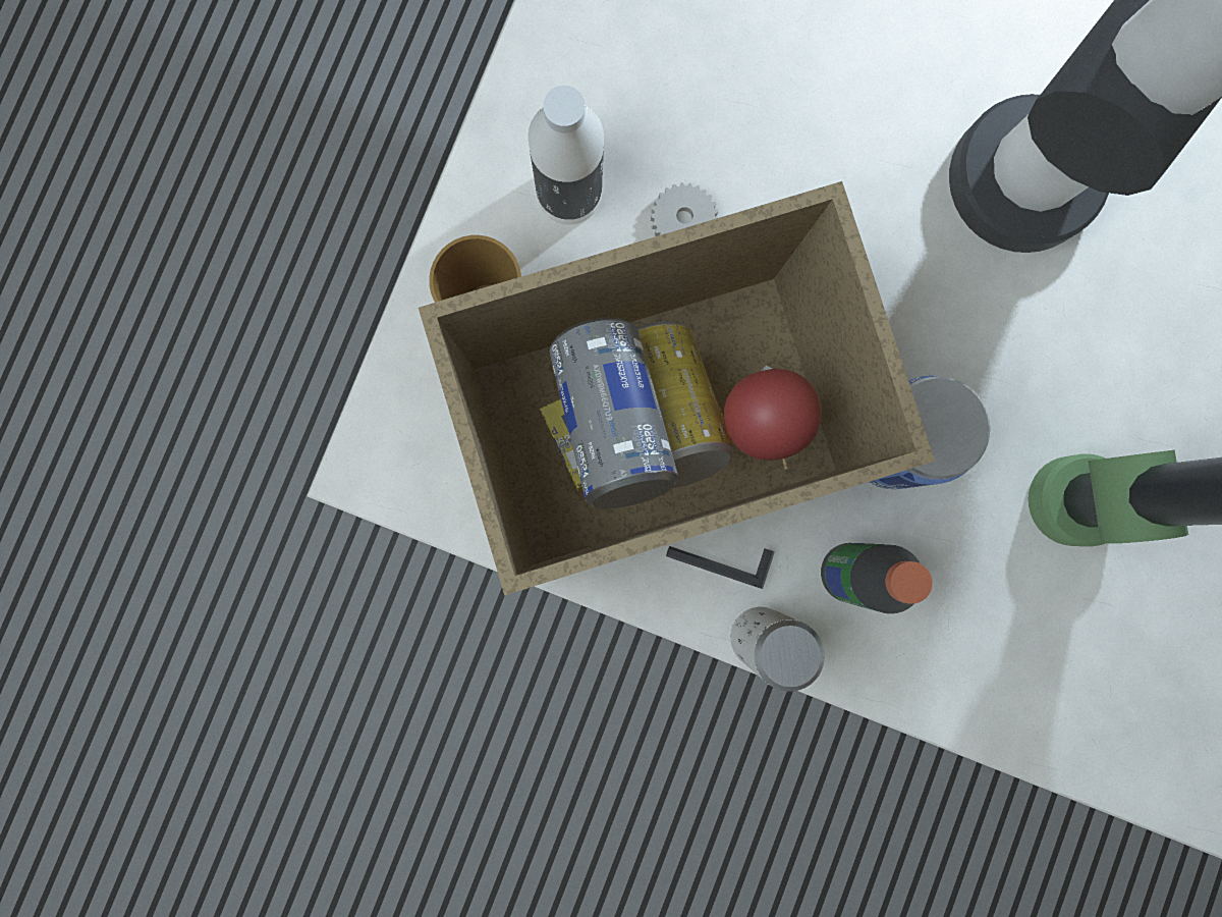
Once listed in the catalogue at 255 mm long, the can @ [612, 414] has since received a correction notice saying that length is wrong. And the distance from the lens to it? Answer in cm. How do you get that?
True span ≈ 13.1 cm
Edge pixels: (589, 319), (635, 503)
Span in the image = sqrt((635 - 589)^2 + (503 - 319)^2) = 190 px
Focal length ≈ 1000 px
Depth = focal length * true span / span in the image = 1000 * 13.1 / 190 = 68.9 cm
